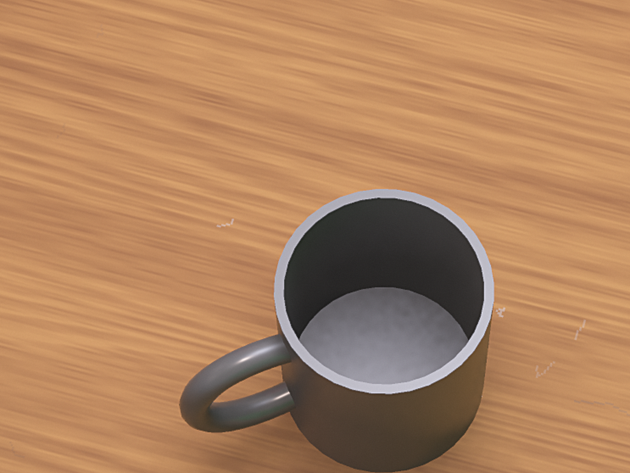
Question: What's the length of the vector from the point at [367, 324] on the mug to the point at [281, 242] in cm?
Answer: 4.4

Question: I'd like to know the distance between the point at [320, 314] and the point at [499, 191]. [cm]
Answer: 7.9

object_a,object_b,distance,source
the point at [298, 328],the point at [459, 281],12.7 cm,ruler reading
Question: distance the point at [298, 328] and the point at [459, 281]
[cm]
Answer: 12.7

